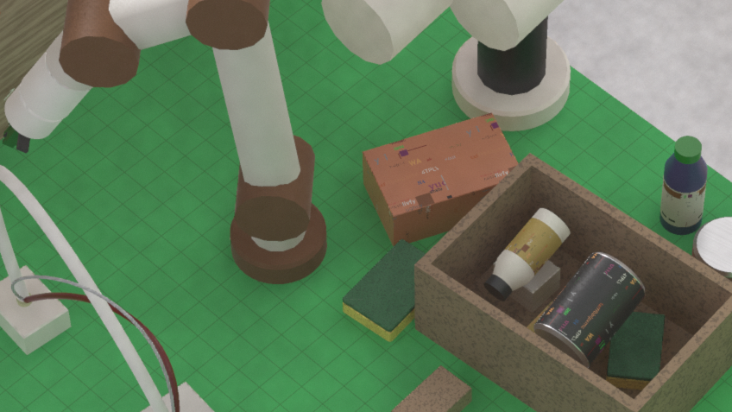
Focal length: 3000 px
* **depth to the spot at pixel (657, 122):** 4.72 m.
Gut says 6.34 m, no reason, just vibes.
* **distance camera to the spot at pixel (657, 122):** 4.72 m.
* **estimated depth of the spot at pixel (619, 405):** 3.13 m.
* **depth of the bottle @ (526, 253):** 3.28 m.
